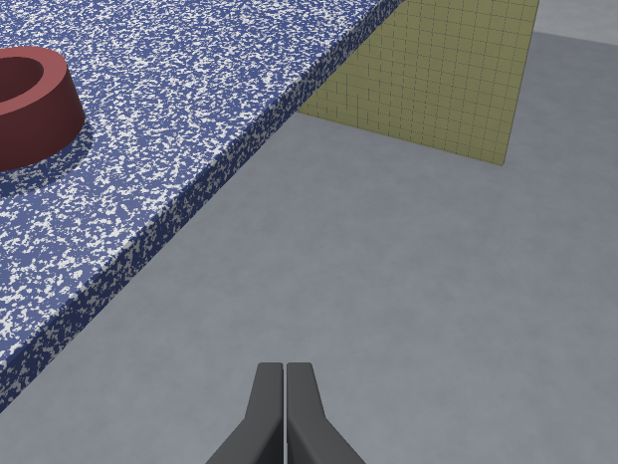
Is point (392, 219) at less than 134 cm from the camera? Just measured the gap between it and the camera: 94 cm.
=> yes
